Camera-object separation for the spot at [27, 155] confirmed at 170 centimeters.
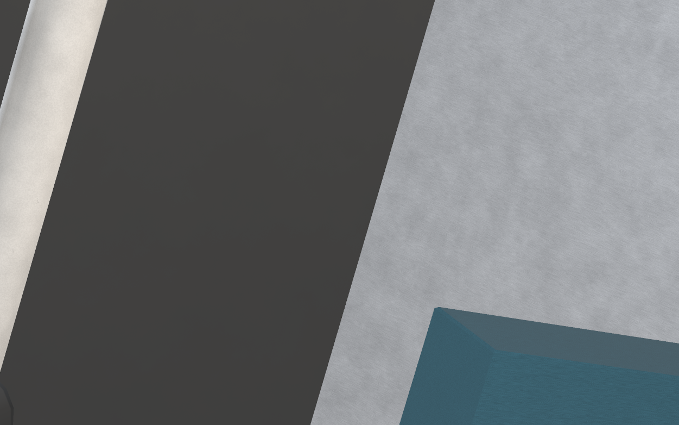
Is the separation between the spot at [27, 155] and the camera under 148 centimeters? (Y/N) N
